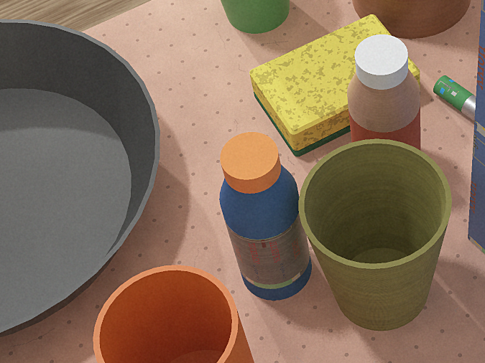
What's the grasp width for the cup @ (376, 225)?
Looks like 7.6 cm.
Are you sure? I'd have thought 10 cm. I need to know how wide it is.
It measures about 7.6 cm.
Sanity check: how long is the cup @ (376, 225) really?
10.6 cm.
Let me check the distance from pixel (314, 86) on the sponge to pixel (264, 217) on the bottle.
15.2 cm
